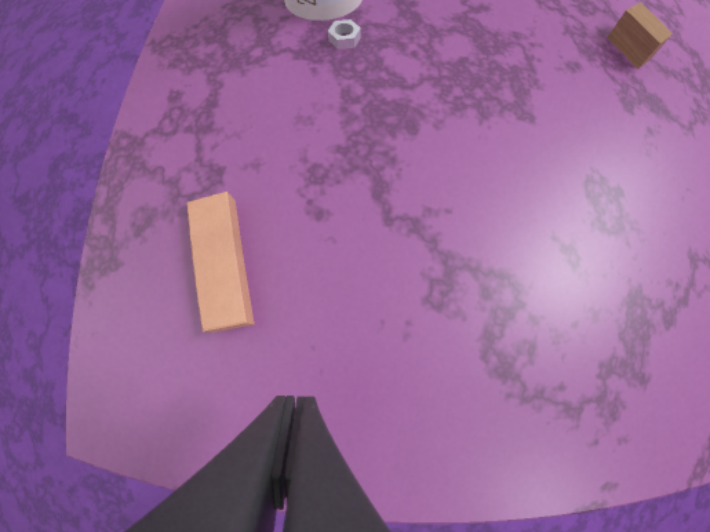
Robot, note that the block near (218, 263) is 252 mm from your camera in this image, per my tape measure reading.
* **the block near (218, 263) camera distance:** 252 mm.
